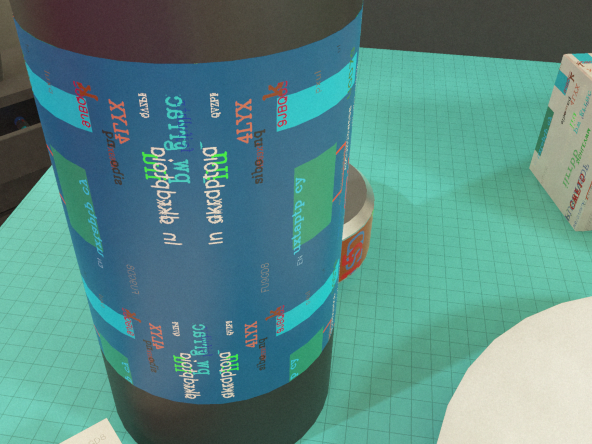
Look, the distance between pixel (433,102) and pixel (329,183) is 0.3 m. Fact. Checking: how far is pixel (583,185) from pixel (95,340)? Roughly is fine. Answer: Approximately 0.25 m
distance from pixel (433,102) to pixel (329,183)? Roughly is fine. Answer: 0.3 m
